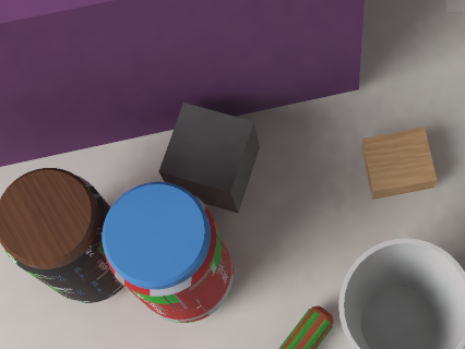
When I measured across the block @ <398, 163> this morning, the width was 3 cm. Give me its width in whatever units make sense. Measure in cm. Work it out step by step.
True span = 3.0 cm, as given
Answer: 3.0 cm
